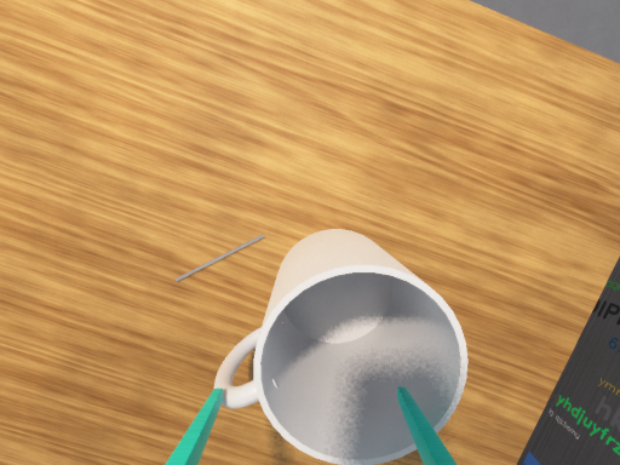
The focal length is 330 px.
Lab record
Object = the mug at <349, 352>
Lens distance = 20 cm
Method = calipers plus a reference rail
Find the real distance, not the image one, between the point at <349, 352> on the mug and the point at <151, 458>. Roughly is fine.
16 cm

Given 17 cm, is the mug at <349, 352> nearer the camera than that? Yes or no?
no

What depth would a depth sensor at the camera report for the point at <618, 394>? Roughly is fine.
36 cm

